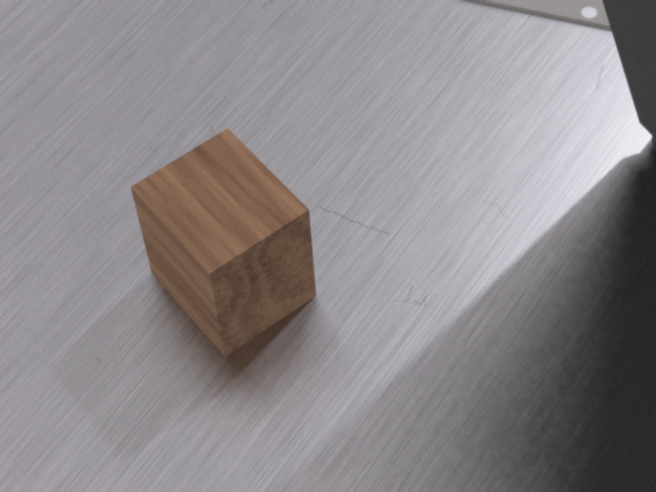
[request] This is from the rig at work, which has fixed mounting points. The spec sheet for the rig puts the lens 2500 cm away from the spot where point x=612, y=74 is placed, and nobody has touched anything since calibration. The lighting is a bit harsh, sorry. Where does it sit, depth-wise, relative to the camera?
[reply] That 2500 cm doesn't fit this picture. I'd estimate 46.1 cm.
